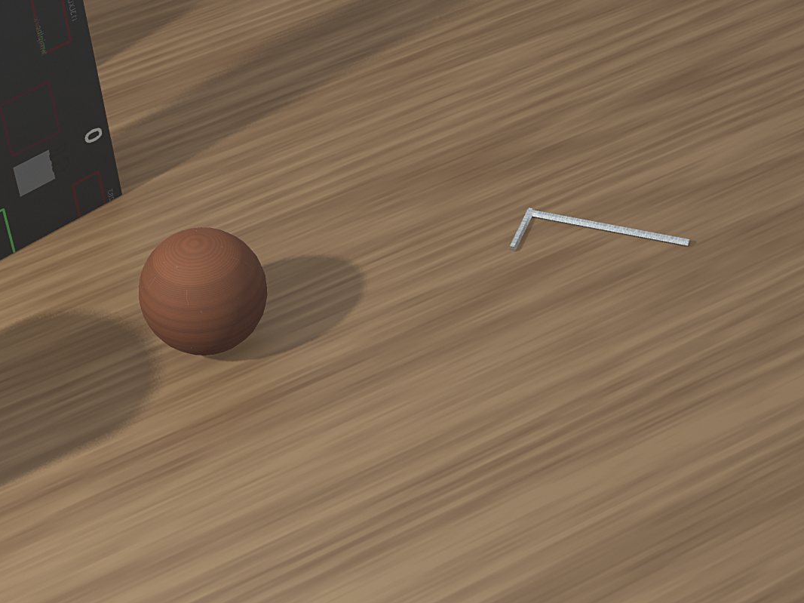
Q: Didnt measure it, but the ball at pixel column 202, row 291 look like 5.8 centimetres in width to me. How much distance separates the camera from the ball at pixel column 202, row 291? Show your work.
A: True size ≈ 5.6 cm
Opposite edges: (157, 246), (247, 336)
Size in pixels = √((247 − 157)² + (336 − 246)²) = 127 px
Focal length ≈ 1910 px
Distance from the camera = focal length × true size / size in pixels = 1910 × 5.6 / 127 = 84.2 cm
